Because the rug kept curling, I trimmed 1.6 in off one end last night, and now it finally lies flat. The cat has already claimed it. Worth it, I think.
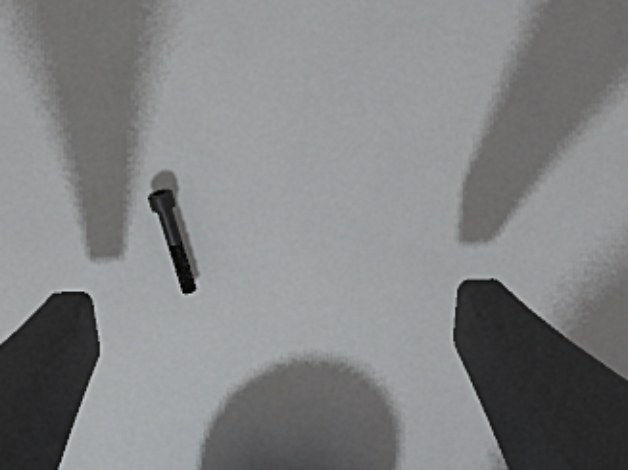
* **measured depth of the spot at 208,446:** 6 in
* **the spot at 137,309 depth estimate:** 5 in
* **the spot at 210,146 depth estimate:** 5 in
